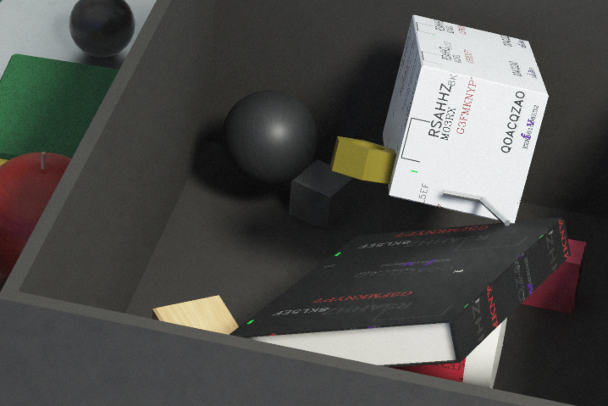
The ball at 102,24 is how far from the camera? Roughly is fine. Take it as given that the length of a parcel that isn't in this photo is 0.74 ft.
approx. 6 ft
